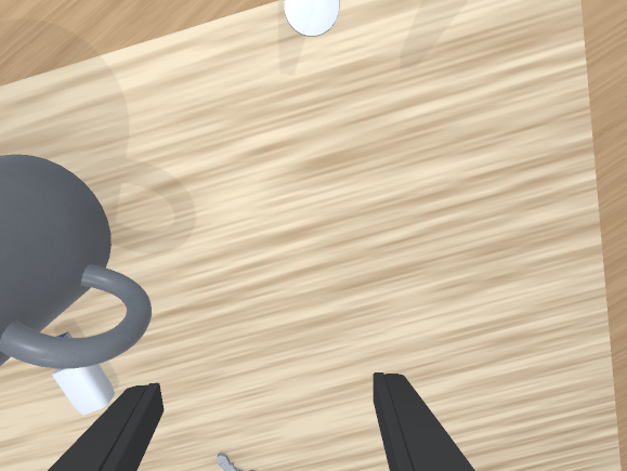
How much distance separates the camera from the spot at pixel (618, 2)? 18.9 cm
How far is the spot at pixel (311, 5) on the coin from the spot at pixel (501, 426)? 24.6 cm
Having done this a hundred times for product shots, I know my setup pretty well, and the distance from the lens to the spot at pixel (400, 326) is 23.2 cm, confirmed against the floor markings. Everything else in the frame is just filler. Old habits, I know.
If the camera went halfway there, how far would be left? 11.6 cm
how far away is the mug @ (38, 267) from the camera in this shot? 15.6 cm
